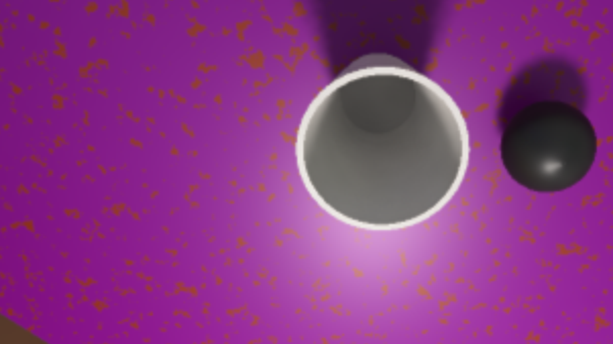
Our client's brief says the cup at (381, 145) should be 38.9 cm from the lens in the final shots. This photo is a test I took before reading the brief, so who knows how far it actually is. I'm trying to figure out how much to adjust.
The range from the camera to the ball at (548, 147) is 26.1 cm.
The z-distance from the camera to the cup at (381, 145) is 30.7 cm.
